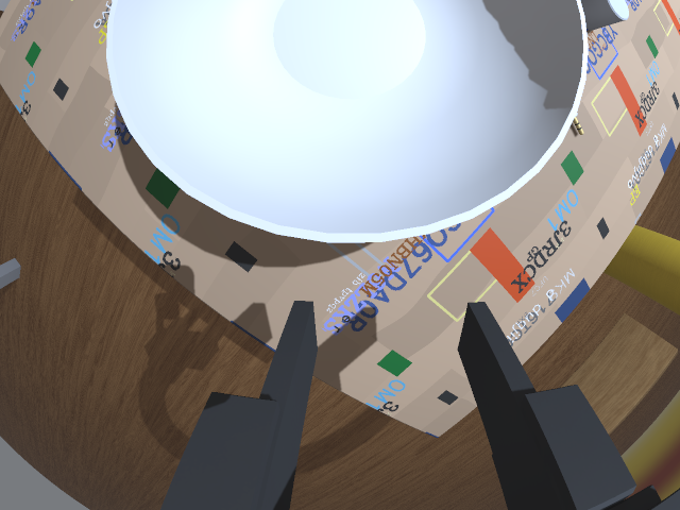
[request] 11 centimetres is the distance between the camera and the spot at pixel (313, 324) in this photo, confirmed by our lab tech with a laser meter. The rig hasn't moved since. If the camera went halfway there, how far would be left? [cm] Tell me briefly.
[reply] It works out to 5.5cm.
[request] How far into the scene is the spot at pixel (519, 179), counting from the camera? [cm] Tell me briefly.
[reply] The camera depth at the spot at pixel (519, 179) is 9.1cm.
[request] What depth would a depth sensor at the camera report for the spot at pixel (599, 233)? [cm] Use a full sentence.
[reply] In camera coordinates, the spot at pixel (599, 233) has a depth of 16.4cm.
